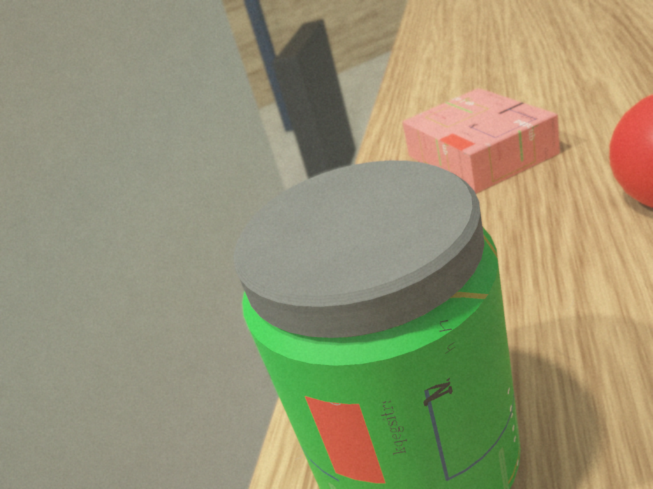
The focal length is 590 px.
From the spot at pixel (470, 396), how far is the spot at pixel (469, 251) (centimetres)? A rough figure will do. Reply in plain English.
Around 5 cm, point to point.
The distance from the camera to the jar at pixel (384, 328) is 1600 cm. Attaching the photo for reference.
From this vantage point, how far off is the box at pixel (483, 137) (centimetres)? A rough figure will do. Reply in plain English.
39 cm.
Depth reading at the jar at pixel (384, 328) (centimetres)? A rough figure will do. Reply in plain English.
1600 cm can't be right. It looks like about 15 cm.
